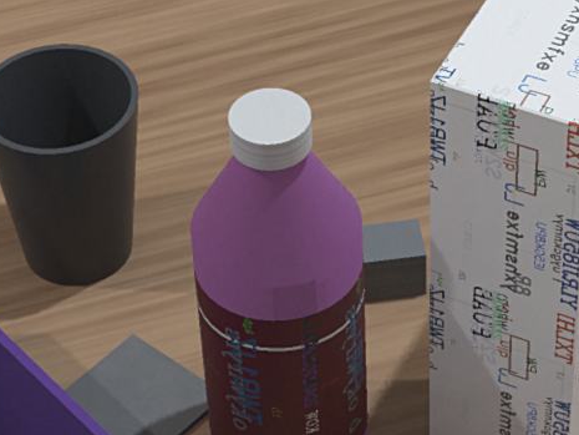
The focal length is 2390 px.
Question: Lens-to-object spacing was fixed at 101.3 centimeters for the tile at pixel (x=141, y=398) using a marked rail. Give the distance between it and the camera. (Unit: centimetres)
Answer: 101.3 cm.

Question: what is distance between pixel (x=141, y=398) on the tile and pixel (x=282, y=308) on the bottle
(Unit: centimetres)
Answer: 14.1 cm.

